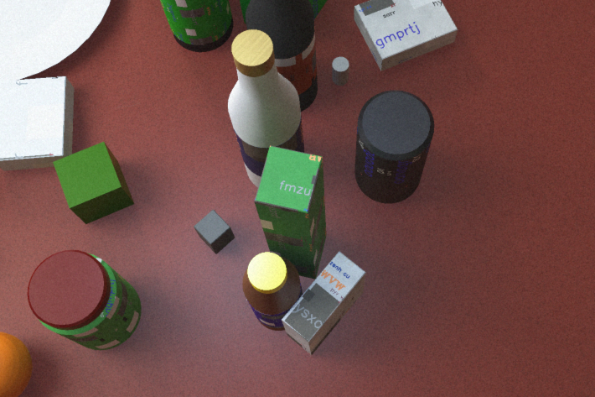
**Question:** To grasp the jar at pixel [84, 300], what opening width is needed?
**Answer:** 6.8 centimetres

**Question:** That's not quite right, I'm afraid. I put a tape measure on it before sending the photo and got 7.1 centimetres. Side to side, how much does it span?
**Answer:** 7.1 centimetres

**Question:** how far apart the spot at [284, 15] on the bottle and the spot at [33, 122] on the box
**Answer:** 30.6 centimetres

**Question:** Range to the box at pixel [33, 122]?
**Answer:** 79.8 centimetres

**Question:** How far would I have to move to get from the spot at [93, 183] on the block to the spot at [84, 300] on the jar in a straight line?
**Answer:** 14.5 centimetres

